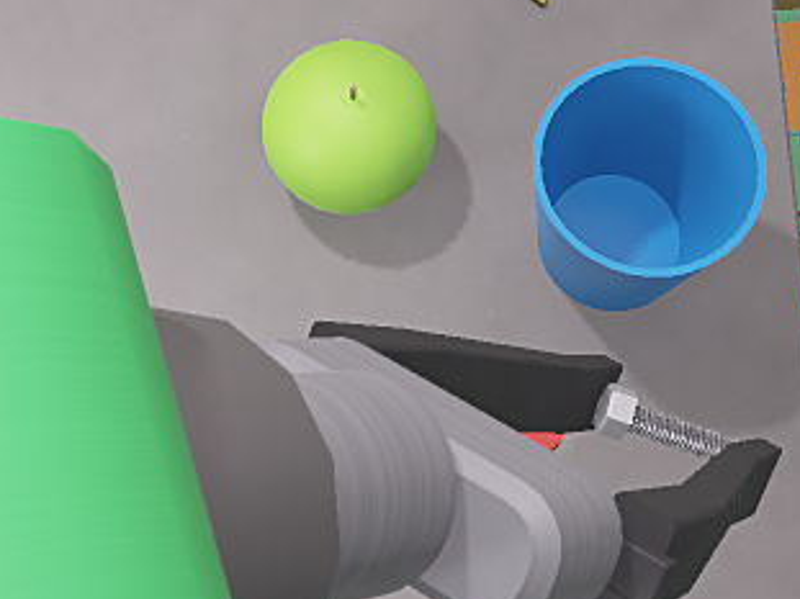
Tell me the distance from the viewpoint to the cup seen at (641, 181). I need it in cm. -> About 87.8 cm.
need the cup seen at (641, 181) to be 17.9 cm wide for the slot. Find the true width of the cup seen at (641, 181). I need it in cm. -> About 9.1 cm.
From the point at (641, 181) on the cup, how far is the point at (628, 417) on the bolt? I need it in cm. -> About 33.3 cm.
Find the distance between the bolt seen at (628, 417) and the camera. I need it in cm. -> About 55.8 cm.
